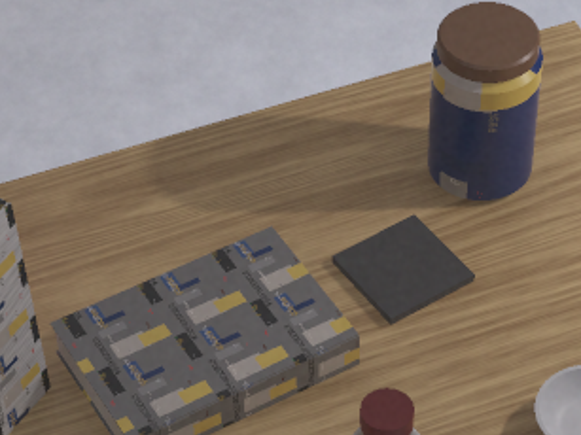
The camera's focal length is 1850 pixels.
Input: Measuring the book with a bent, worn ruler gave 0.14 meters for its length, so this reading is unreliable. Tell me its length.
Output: 0.17 meters
